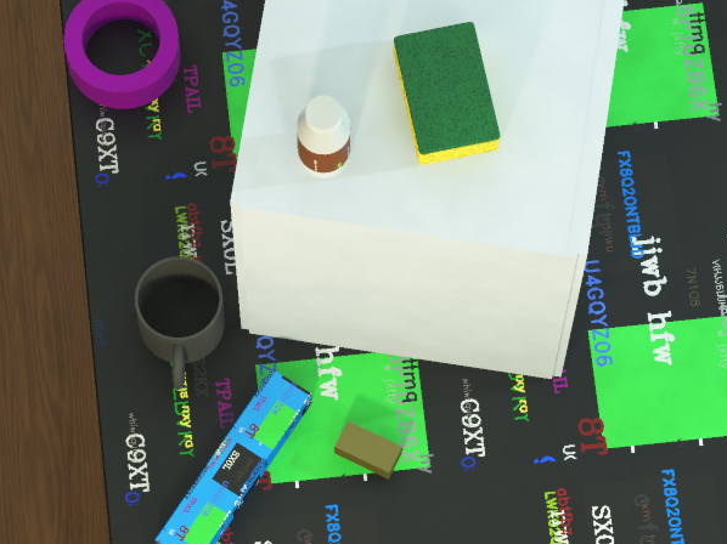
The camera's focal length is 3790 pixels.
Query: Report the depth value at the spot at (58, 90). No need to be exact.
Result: about 4.6 meters
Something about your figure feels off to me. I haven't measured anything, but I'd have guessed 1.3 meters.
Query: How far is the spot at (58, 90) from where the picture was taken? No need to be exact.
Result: about 4.6 meters
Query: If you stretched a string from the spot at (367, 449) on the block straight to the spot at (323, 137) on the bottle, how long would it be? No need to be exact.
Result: about 0.5 meters
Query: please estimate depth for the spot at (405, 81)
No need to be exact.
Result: about 3.2 meters
